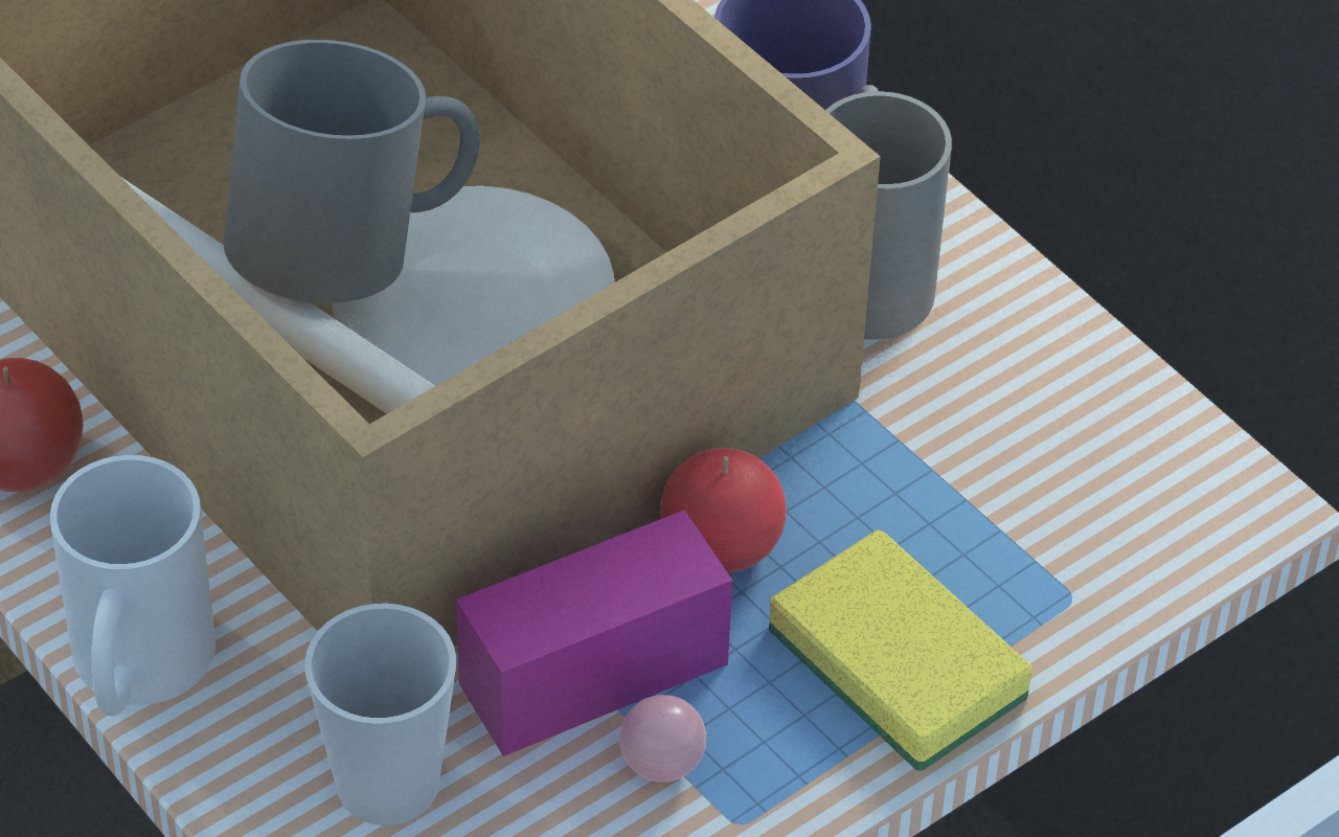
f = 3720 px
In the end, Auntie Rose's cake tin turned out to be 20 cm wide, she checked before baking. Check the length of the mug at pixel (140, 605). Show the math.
Distance from the camera ≈ 171.4 cm
Edge pixels: (116, 456), (155, 702)
Span in the image = √((155 - 116)² + (702 - 456)²) = 249 px
True span = distance from the camera · span in the image / focal length = 171.4 · 249 / 3720 = 11.5 cm
